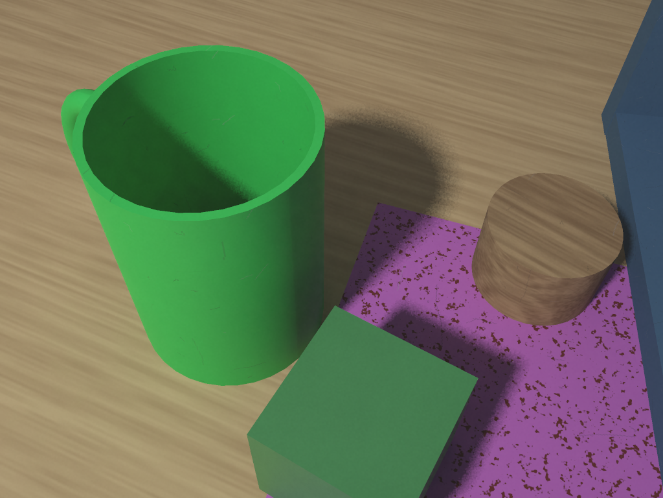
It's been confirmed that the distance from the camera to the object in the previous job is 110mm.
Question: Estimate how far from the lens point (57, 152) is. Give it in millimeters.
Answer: 350mm

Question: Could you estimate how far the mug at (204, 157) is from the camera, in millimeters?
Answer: 275mm

